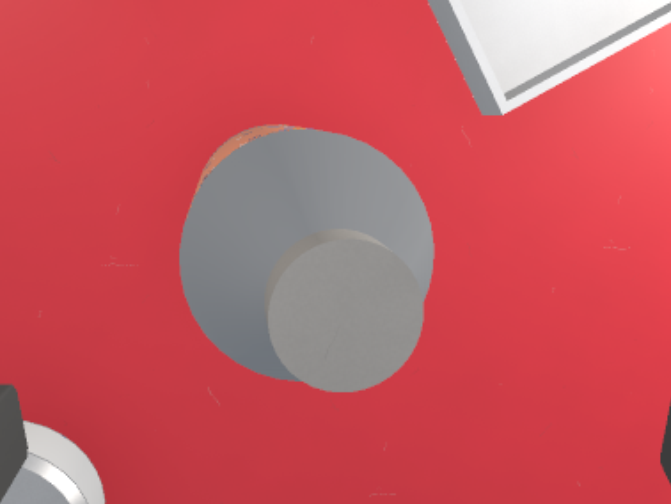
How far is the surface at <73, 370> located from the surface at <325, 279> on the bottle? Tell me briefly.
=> Roughly 9 inches in a straight line.
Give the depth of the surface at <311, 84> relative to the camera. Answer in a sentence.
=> The surface at <311, 84> sits about 13 inches away.
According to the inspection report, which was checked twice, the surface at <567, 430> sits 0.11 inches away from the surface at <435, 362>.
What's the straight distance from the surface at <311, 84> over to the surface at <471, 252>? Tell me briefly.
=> Straight line: 4.3 inches.
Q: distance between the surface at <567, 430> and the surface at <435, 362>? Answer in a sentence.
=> It looks closer to 3.2 inches, so I'd double-check that 0.11 inches.
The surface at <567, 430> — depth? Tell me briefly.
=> 14.9 inches or so.
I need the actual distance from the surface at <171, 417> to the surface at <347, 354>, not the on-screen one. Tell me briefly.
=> Close to 8.8 inches.
